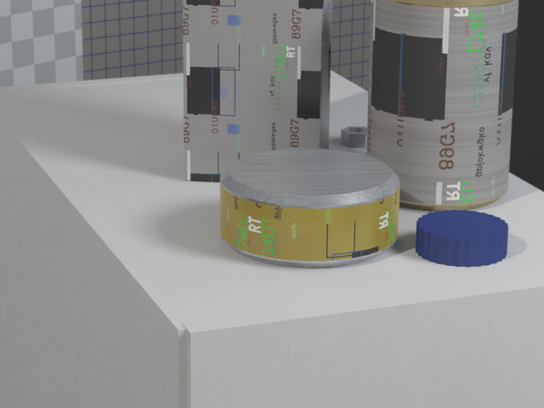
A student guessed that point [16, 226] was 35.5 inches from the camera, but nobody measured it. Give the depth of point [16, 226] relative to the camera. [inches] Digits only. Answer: 39
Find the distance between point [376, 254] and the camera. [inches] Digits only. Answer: 30.1
